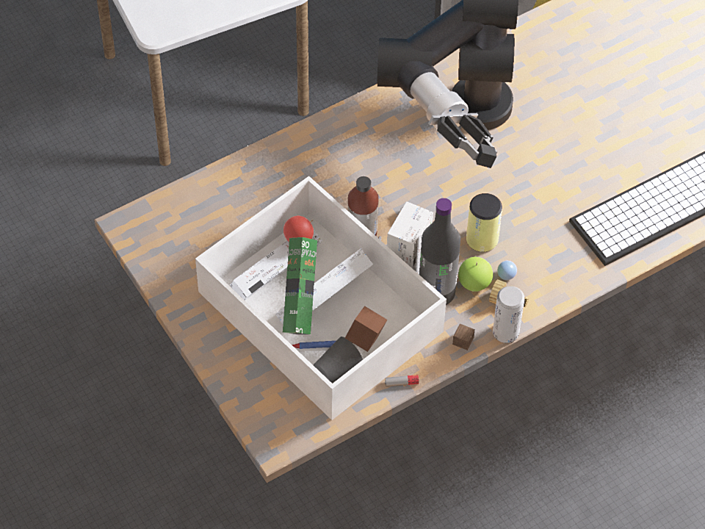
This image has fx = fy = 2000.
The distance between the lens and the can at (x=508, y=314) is 3.9 metres.
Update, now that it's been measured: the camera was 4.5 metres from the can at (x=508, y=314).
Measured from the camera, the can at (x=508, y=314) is 4.5 metres away.
